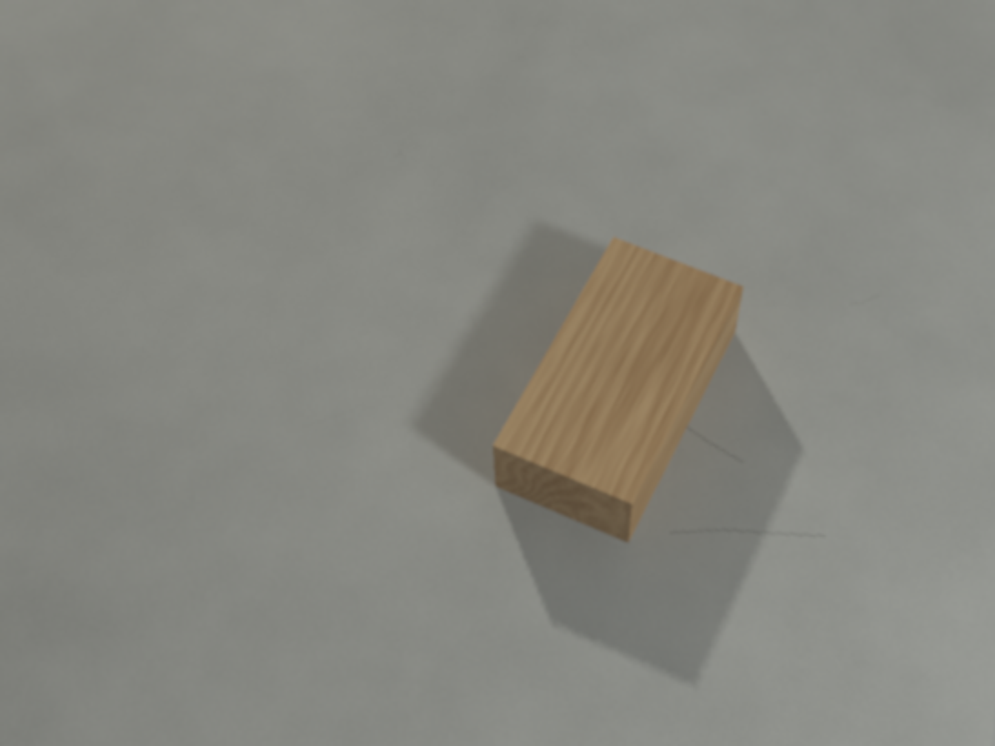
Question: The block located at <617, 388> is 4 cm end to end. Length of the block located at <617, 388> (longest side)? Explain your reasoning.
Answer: Actual span = 4.0 cm (as stated)
No estimate is needed, so the answer is 4.0 cm.
